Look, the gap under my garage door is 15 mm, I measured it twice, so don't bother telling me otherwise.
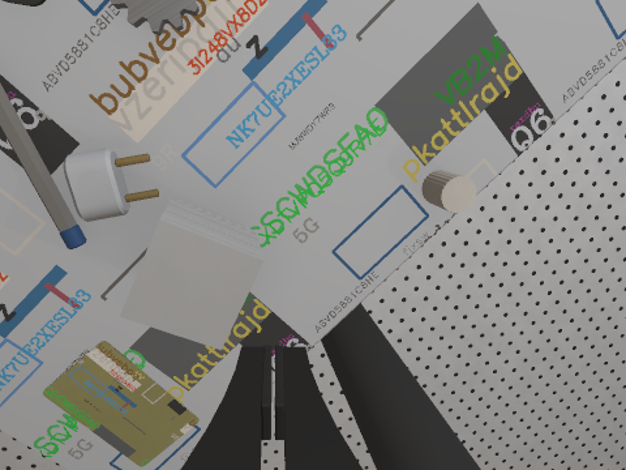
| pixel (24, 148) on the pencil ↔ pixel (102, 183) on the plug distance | 44 mm. |
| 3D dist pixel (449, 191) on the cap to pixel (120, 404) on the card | 241 mm. |
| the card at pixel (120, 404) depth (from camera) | 260 mm. |
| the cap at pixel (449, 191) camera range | 239 mm. |
